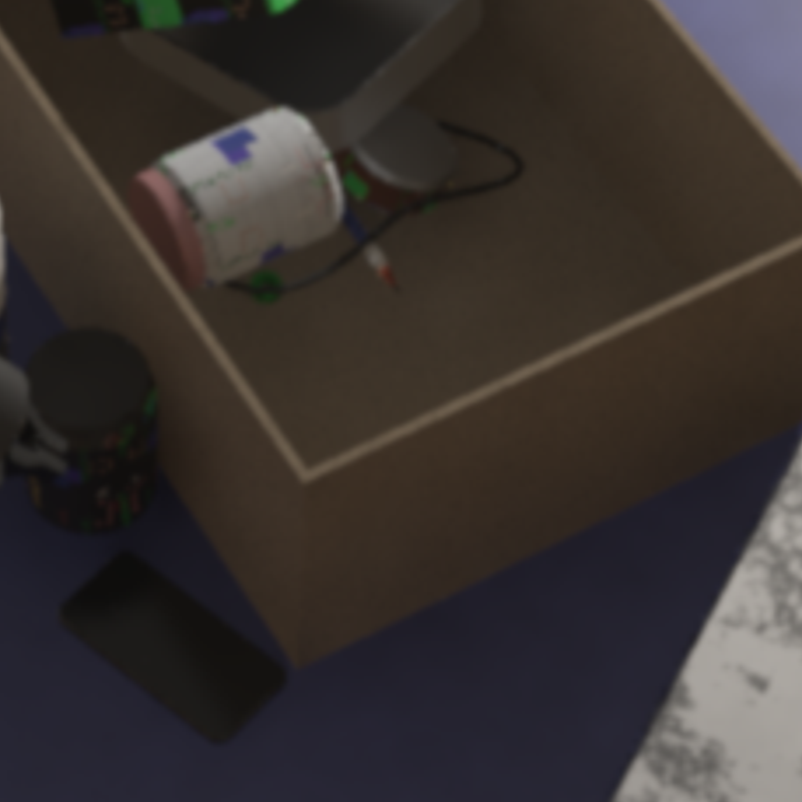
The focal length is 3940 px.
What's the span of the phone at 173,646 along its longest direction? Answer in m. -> about 0.15 metres
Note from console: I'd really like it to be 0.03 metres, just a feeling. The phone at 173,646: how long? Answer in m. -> about 0.15 metres
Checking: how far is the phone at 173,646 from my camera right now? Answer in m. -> about 2.57 metres
